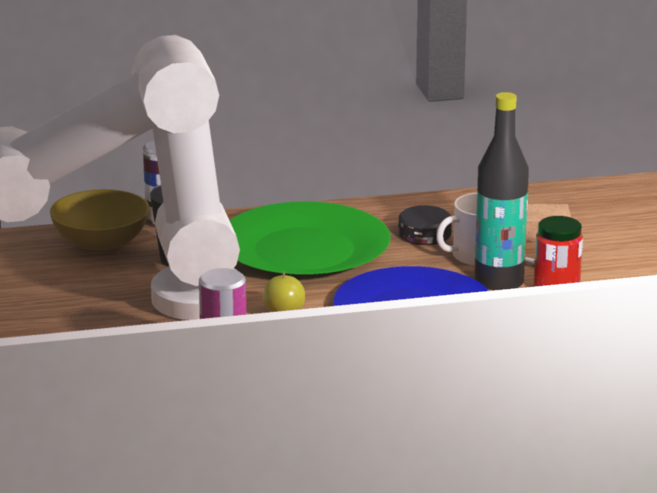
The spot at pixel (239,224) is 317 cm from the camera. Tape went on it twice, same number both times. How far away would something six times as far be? 1902 cm
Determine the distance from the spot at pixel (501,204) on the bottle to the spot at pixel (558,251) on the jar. 10 cm
